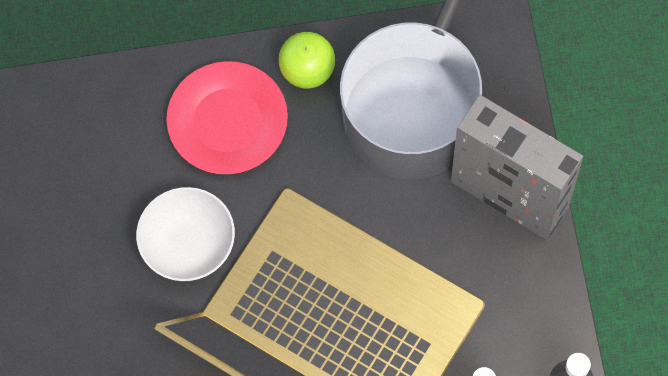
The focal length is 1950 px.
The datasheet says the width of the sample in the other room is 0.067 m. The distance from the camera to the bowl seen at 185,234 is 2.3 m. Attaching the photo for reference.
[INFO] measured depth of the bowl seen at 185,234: 2.3 m
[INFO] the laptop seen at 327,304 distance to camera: 2.26 m
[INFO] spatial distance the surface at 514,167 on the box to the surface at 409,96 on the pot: 0.25 m
